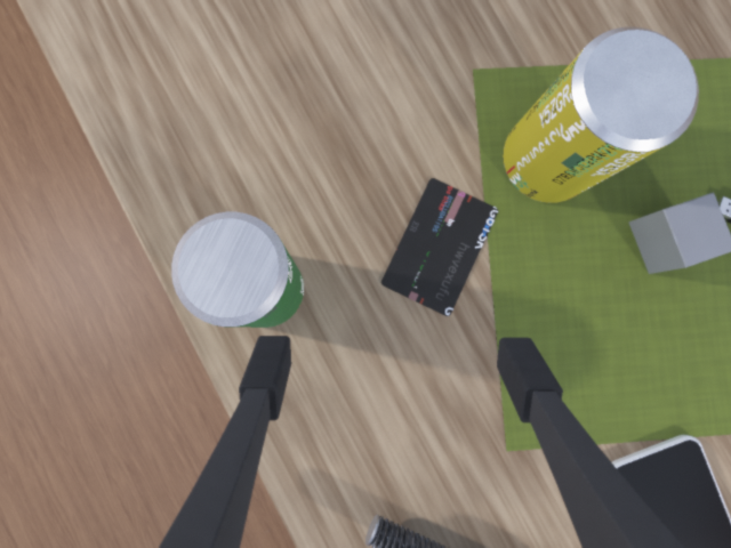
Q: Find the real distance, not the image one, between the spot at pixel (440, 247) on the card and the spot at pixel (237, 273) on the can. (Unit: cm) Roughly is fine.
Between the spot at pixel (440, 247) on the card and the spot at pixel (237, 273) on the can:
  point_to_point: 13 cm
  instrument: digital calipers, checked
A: 13 cm
